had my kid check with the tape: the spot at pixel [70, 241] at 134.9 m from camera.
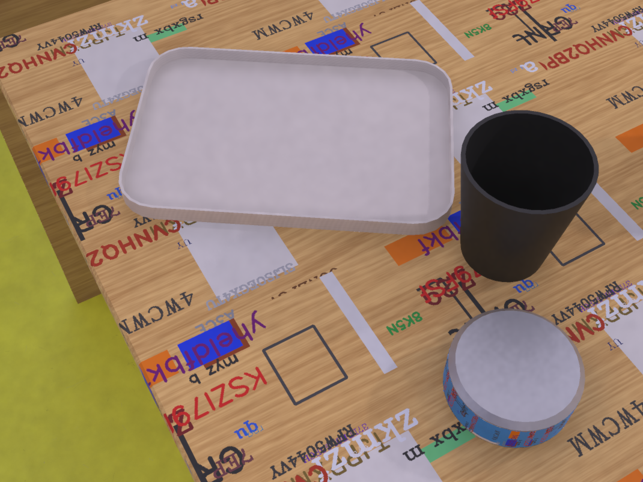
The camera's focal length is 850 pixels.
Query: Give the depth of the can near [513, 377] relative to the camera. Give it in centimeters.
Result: 52.2 cm
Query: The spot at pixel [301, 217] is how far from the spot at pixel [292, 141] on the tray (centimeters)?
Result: 8.4 cm
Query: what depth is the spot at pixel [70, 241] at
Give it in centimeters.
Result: About 134.9 cm, going by the photo. Is 134.9 m a typo?
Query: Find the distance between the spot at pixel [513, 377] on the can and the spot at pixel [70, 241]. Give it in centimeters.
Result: 97.7 cm
